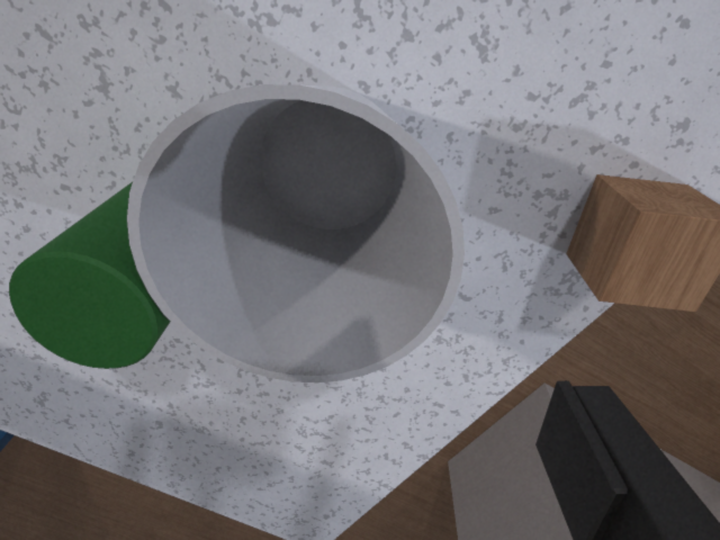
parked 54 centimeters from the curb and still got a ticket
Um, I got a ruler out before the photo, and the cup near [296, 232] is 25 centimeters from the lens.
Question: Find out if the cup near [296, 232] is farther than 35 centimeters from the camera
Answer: No

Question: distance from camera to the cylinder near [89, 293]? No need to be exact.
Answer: Around 17 centimeters

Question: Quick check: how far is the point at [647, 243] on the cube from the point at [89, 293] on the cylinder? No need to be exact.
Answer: Around 23 centimeters

